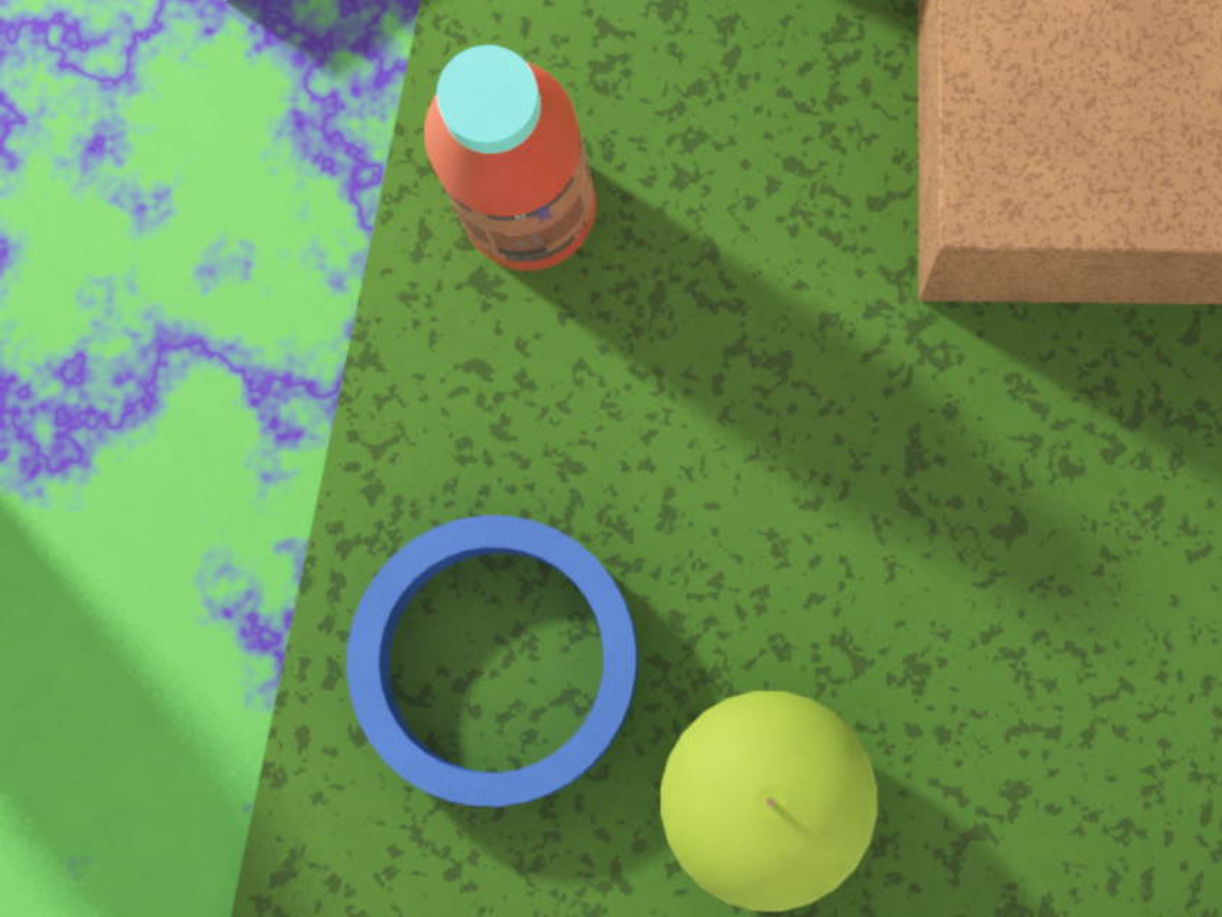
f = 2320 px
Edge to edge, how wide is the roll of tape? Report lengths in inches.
3.8
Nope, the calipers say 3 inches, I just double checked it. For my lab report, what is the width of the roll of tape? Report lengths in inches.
3
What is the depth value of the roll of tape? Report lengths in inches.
24.2
